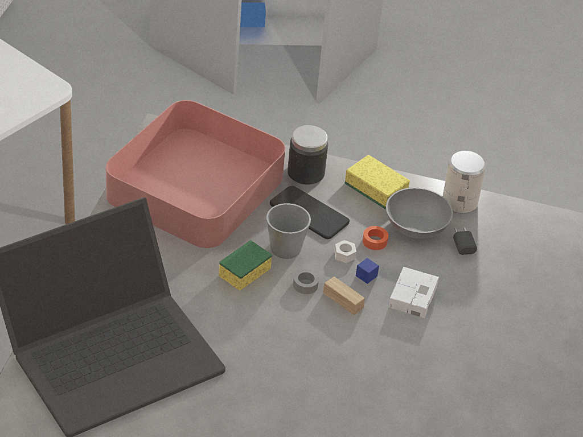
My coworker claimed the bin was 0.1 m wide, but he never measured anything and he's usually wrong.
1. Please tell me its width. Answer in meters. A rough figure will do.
0.3
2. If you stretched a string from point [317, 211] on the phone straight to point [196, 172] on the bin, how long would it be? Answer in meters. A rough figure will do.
0.3
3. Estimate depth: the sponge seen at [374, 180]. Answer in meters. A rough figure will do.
3
